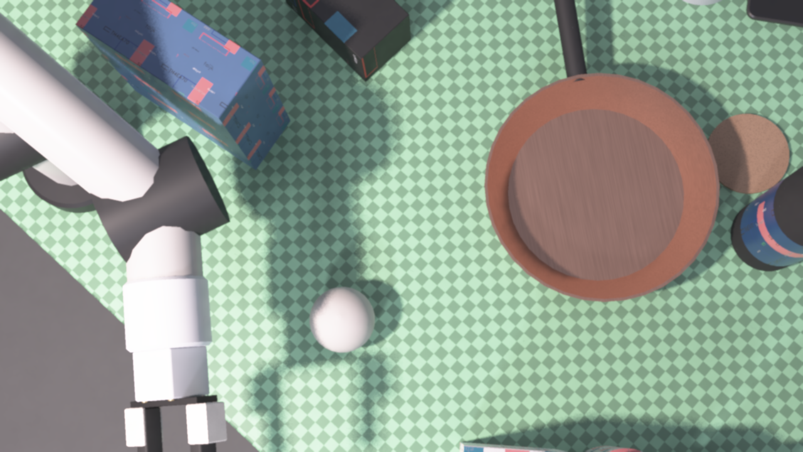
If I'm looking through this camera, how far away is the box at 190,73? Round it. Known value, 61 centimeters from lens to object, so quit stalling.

61 centimeters

